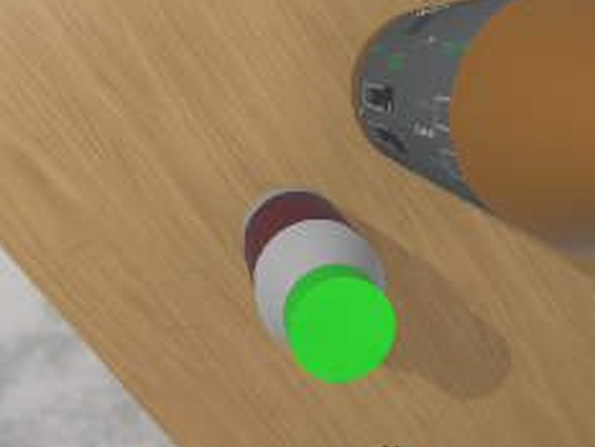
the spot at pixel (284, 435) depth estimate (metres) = 0.32
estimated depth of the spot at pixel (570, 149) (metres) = 0.14
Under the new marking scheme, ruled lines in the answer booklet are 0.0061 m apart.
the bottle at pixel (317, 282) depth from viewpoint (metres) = 0.2
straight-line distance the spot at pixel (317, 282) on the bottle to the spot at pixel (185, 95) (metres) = 0.12
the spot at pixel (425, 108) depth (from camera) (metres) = 0.2
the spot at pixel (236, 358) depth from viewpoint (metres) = 0.31
